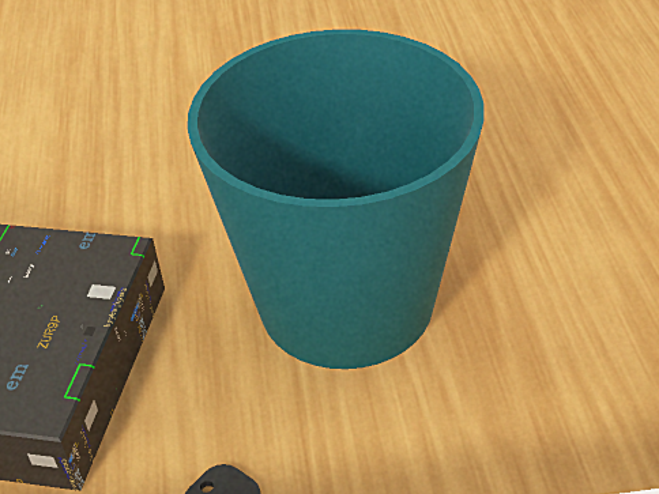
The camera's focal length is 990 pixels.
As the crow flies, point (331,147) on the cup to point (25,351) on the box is 0.123 m.
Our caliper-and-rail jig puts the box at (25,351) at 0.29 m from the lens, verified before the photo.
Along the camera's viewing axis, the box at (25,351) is 0.29 m out.
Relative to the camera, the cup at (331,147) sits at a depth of 0.327 m.
